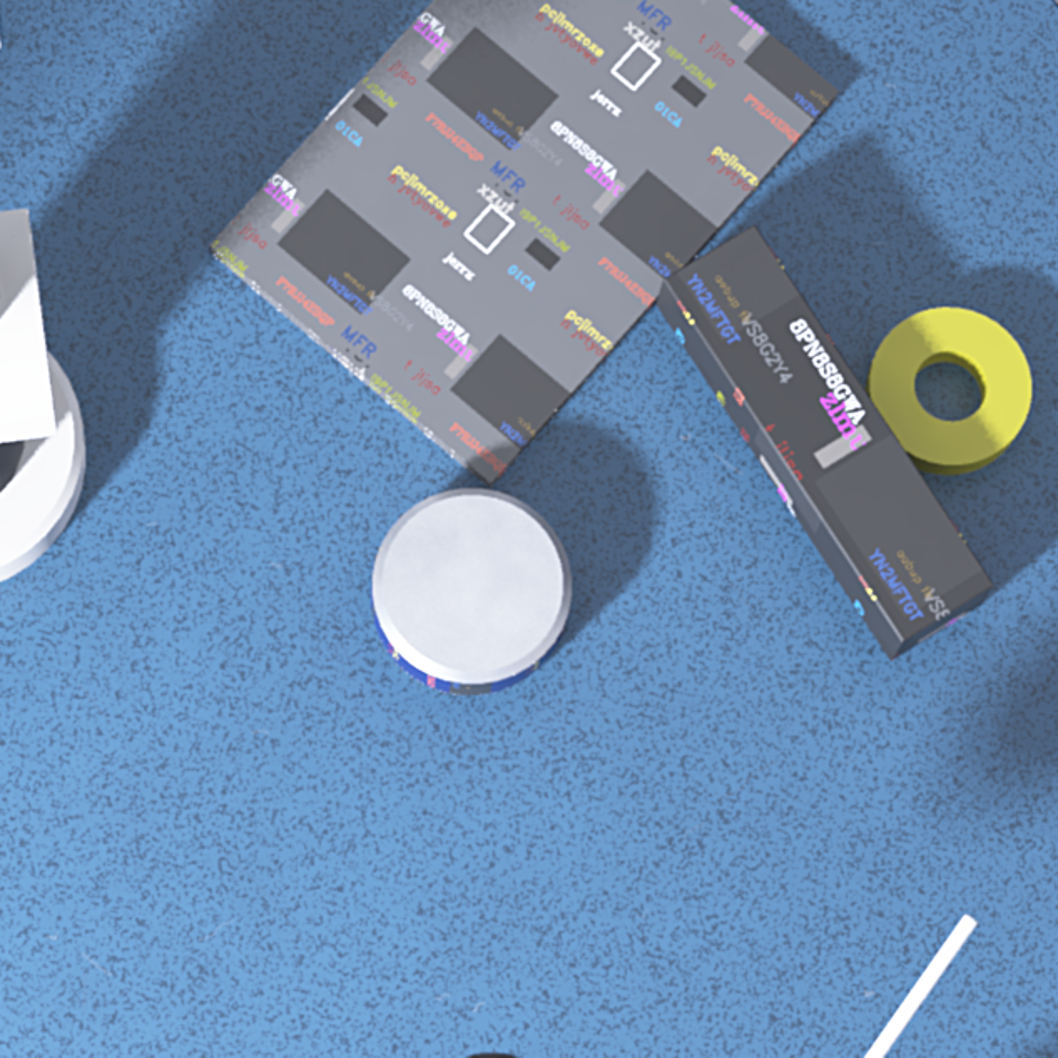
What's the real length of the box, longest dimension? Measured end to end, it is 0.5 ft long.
The overall length of the box works out to 0.5 ft.
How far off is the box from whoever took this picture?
The distance between the lens and the box is 5.7 ft.
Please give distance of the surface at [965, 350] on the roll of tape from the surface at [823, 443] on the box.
A straight line from the surface at [965, 350] on the roll of tape to the surface at [823, 443] on the box would be 0.2 ft long.
